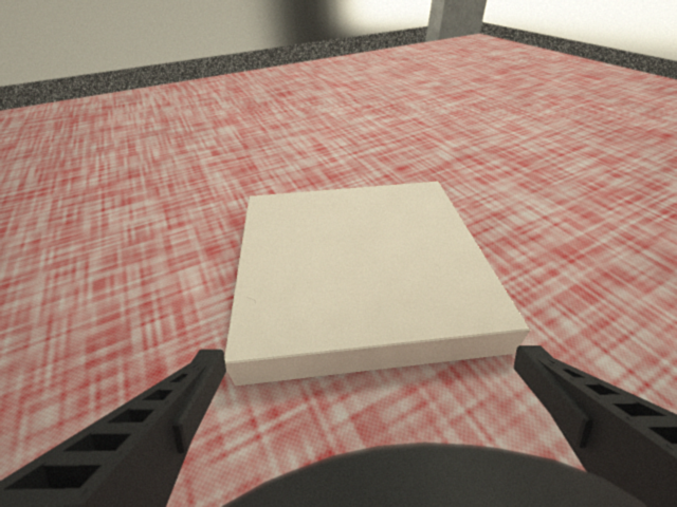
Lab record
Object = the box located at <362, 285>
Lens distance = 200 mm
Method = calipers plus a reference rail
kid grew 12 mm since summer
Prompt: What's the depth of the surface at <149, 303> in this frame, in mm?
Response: 227 mm.

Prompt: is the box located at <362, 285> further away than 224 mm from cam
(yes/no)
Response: No.

